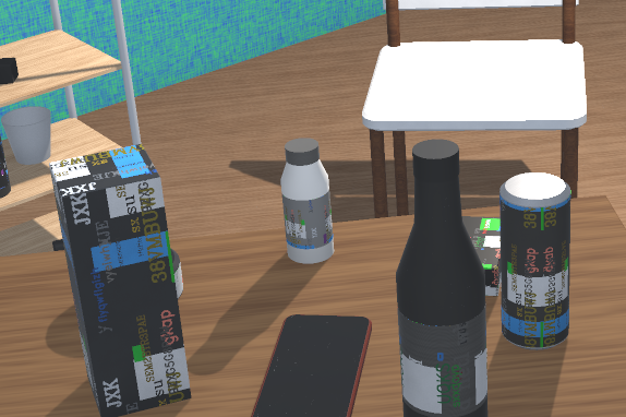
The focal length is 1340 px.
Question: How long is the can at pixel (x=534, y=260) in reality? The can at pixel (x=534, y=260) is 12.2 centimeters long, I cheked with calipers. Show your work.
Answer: Actual size ~ 12.2 cm (from the question)
Answer: 12.2 cm
